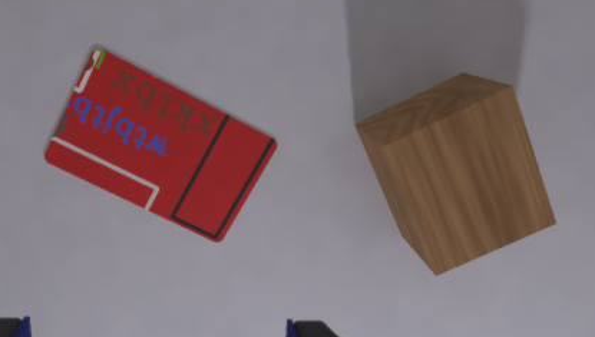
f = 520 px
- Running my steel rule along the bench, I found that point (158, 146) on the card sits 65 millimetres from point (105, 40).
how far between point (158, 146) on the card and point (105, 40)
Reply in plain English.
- I'll go with the given 65 millimetres.
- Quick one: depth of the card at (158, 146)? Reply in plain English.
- The depth is 290 millimetres.
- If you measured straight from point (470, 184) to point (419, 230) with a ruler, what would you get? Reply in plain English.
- I get 34 millimetres.
